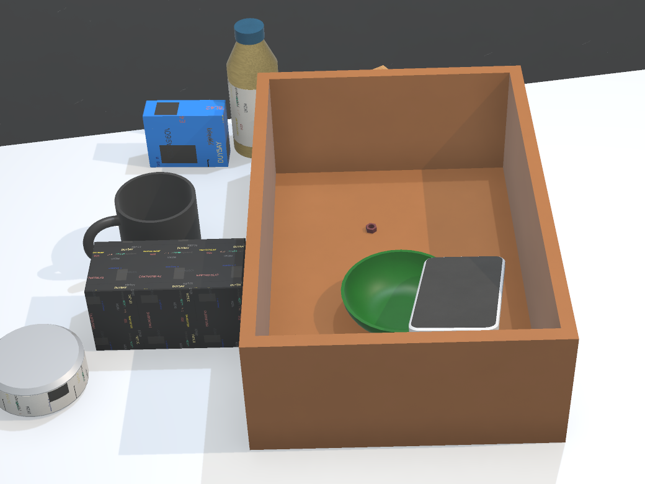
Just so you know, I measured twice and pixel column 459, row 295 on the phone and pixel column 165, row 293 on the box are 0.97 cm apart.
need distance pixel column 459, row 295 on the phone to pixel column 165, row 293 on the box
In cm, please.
It looks closer to 25.2 cm, so I'd double-check that 0.97 cm.

